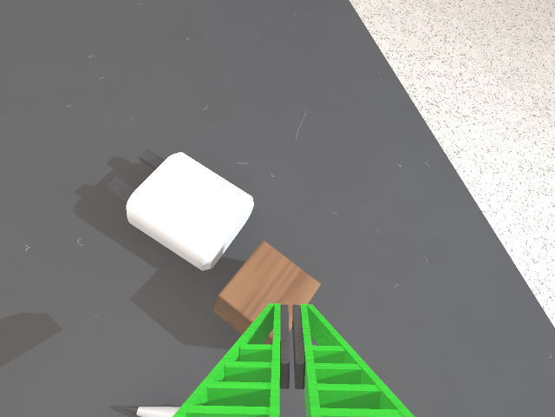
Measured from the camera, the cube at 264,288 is 150 mm away.
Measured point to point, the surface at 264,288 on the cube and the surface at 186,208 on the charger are 51 mm apart.
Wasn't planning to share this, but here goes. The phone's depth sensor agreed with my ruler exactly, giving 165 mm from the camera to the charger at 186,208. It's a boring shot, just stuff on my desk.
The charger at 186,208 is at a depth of 165 mm.
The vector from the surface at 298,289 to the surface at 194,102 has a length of 139 mm.
